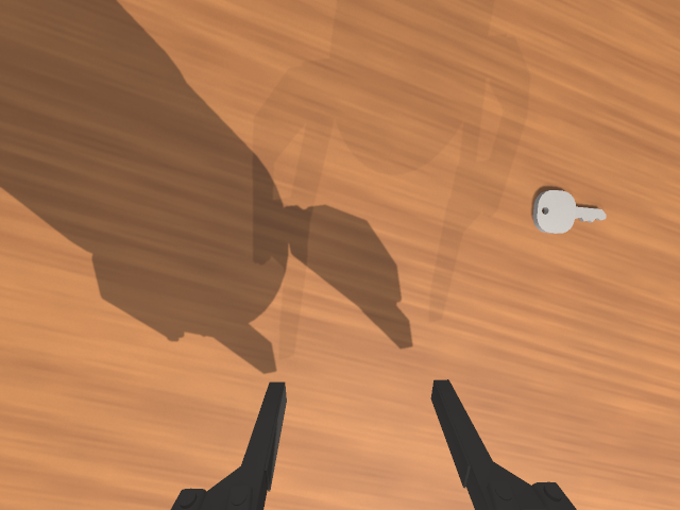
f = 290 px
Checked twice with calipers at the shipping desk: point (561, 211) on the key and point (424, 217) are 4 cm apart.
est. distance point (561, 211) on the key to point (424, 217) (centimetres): 4
